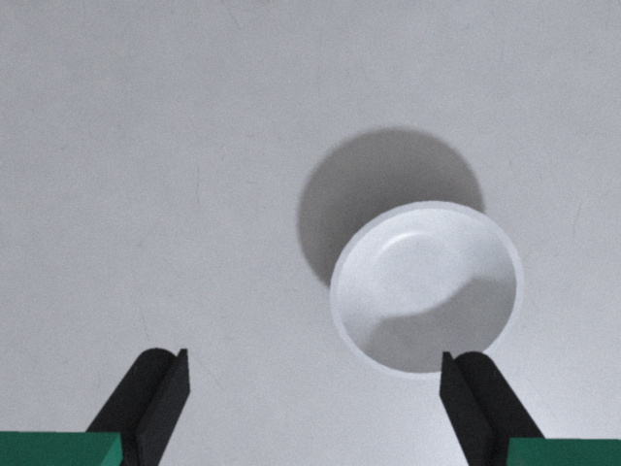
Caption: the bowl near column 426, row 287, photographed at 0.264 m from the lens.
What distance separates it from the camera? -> 0.264 m.
